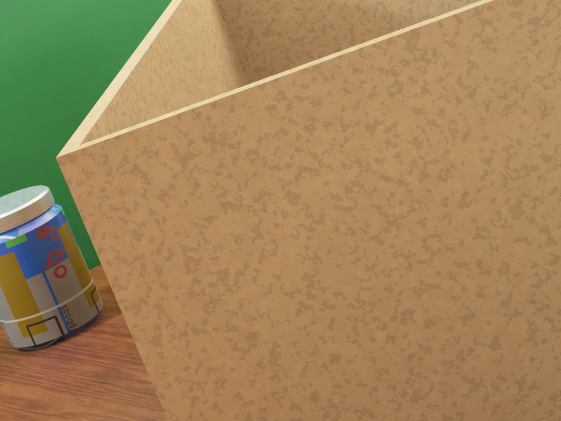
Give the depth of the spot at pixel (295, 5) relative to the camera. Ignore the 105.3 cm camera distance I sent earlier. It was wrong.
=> About 136 cm.
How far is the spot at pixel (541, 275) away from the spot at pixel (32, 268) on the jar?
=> About 57.8 cm.
